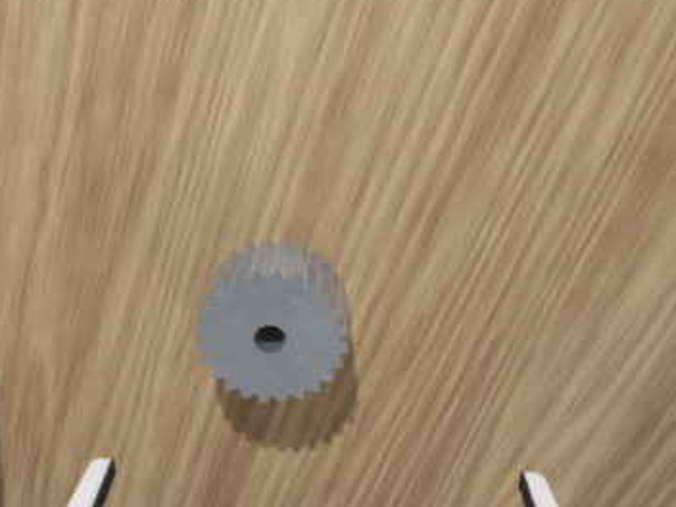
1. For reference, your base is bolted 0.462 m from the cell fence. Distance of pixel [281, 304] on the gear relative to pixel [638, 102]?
It's about 0.121 m.
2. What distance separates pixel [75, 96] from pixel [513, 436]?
Somewhere around 0.192 m.
